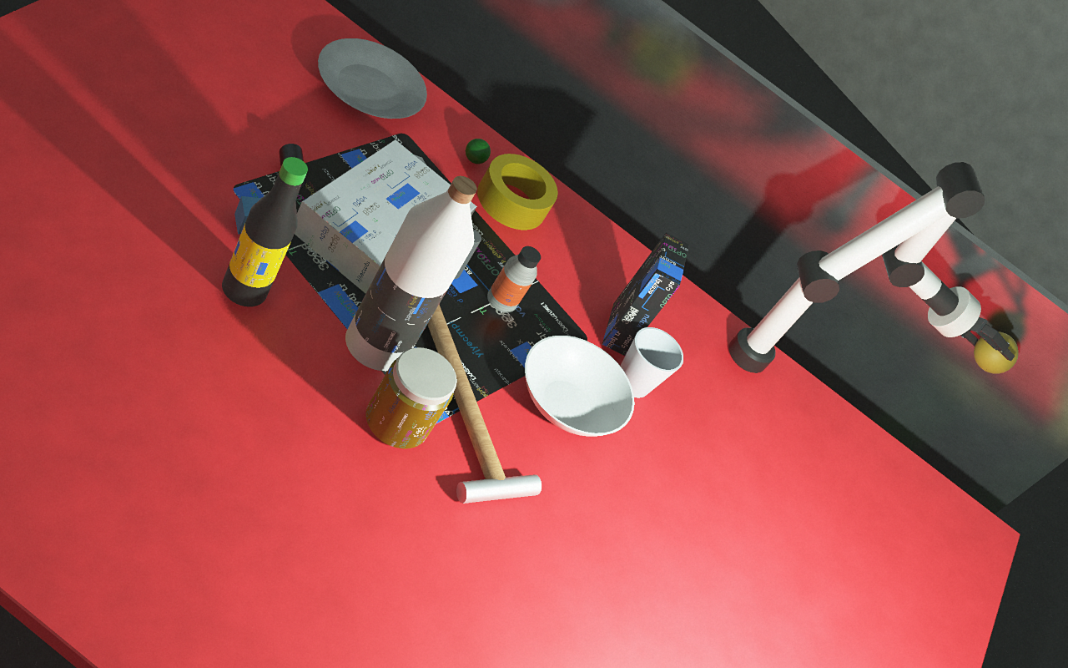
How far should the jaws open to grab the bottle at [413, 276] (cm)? roughly 8 centimetres
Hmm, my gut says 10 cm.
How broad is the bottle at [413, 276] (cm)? Somewhere near 8 centimetres.
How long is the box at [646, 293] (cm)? It's 19 centimetres long.
